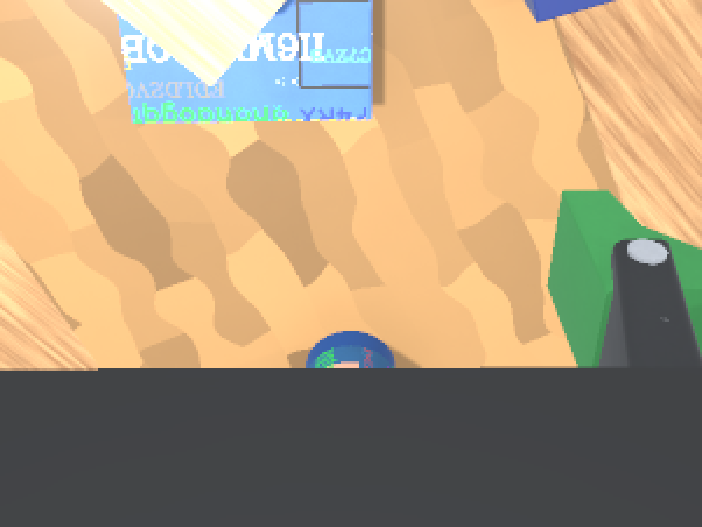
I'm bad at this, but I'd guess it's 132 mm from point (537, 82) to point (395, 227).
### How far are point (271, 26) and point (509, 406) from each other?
Approximately 396 mm

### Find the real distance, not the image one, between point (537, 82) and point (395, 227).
Approximately 116 mm

